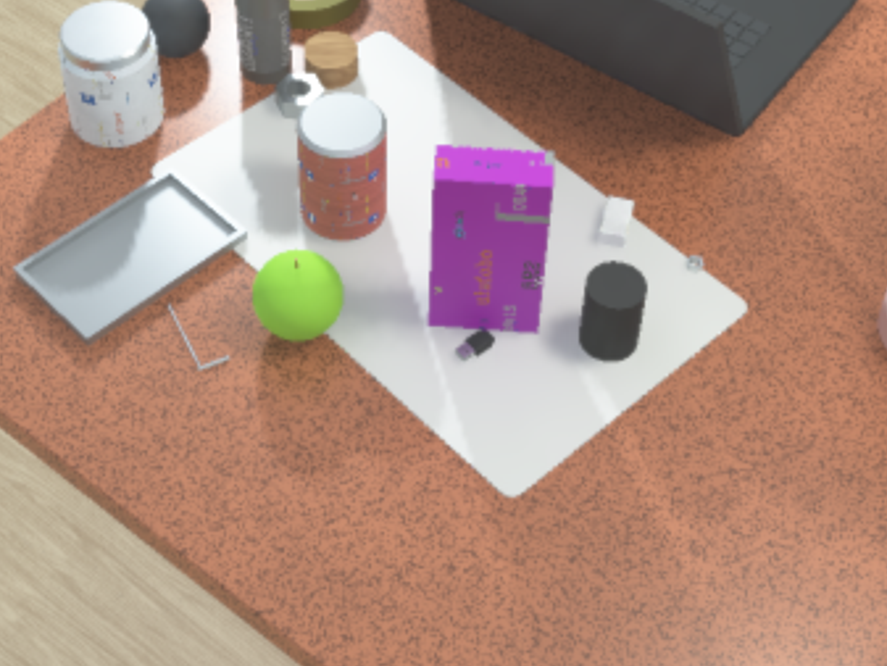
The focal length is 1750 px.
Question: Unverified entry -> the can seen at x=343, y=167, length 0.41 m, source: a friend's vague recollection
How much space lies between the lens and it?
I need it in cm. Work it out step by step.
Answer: True size ≈ 12.5 cm
Endpoints: (342, 93), (342, 240)
Apparent size = 240 - 93 = 147 px
Distance = focal length × true size / apparent size = 1750 × 12.5 / 147 = 148.8 cm
